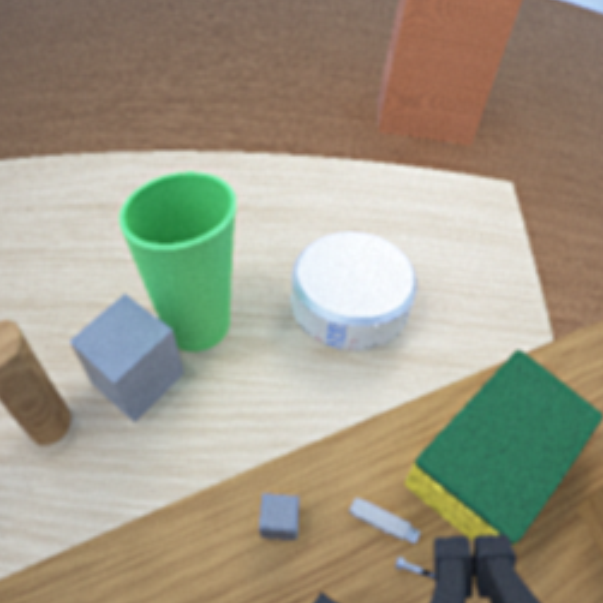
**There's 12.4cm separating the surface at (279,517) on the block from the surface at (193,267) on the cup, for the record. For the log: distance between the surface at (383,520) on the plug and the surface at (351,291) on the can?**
The straight-line distance between the surface at (383,520) on the plug and the surface at (351,291) on the can is 12.9cm.

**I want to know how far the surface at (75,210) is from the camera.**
Along the camera's viewing axis, the surface at (75,210) is 40.6cm out.

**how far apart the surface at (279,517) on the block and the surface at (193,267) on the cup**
Measured point to point, the surface at (279,517) on the block and the surface at (193,267) on the cup are 12.4cm apart.

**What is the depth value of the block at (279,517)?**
The camera is separated from the block at (279,517) by 23.8cm.

